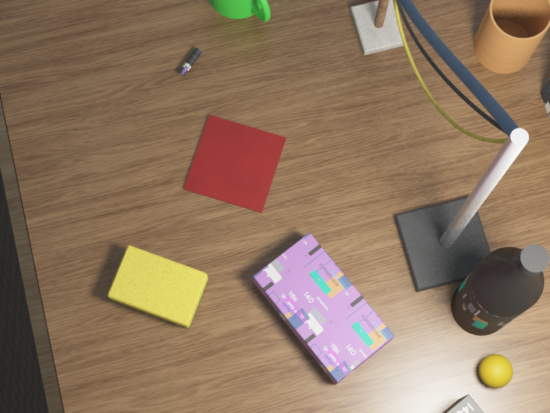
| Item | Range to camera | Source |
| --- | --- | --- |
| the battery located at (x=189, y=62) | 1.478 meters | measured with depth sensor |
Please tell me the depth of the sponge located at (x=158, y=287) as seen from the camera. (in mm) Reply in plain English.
The depth is 1377 mm.
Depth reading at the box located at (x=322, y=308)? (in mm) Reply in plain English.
It's 1361 mm away.
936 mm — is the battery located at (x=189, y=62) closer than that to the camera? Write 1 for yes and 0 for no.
0
